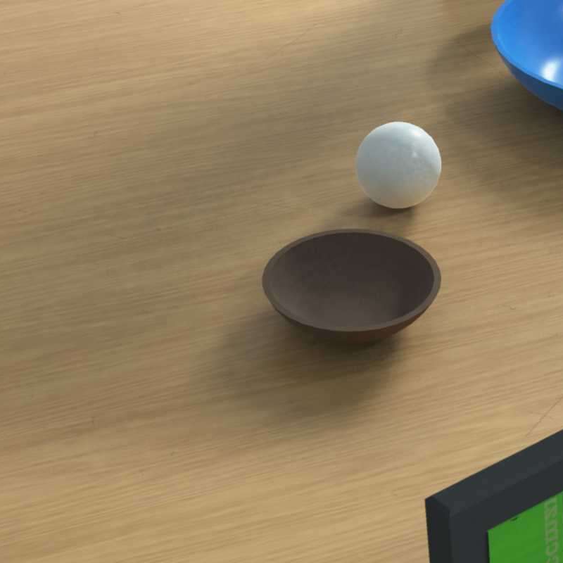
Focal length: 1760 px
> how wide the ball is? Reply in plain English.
About 3.9 cm across.
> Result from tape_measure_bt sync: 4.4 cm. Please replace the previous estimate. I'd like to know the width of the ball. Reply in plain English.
It's 4.4 cm.
